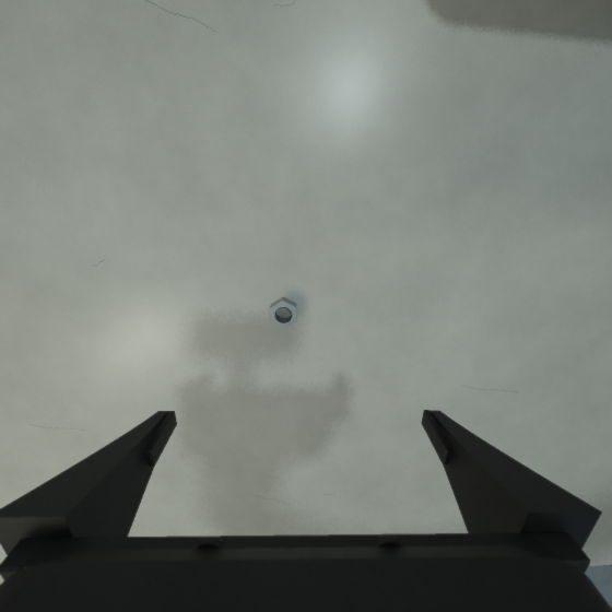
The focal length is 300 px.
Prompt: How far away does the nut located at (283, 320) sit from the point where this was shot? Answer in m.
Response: 0.222

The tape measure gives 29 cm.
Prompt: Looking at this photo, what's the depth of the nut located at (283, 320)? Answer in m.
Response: 0.29

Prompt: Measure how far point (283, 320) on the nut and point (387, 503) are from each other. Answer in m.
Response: 0.285

